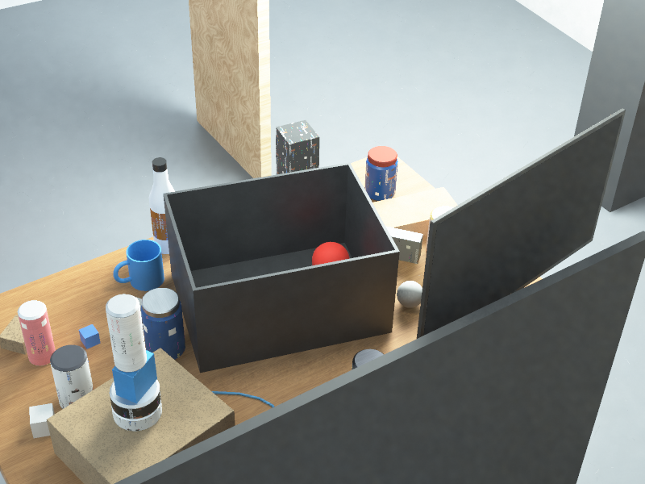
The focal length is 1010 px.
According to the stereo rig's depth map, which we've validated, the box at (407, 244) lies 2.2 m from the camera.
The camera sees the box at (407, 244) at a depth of 2.2 m.
